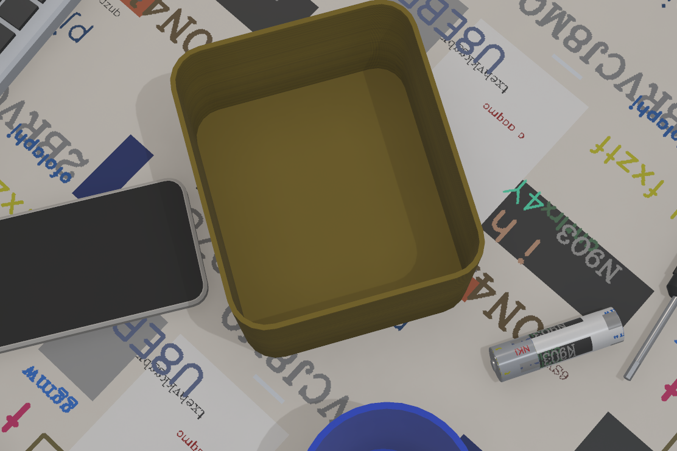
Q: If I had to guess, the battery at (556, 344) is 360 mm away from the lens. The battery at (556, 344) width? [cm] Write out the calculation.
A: Distance ≈ 60.3 cm
Edges: (550, 326), (562, 361)
Size in the image = sqrt((562 - 550)^2 + (361 - 326)^2) = 37 px
Focal length ≈ 1220 px
Actual size = distance * size in the image / focal length = 60.3 * 37 / 1220 = 1.8 cm
